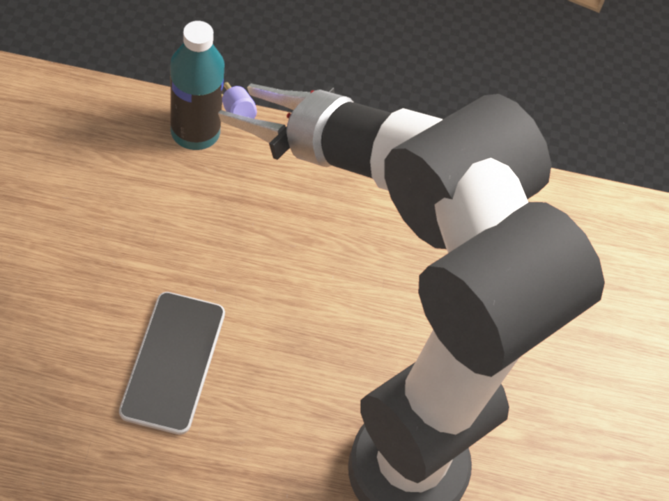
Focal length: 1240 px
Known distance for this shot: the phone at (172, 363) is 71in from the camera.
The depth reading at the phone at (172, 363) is 71in.
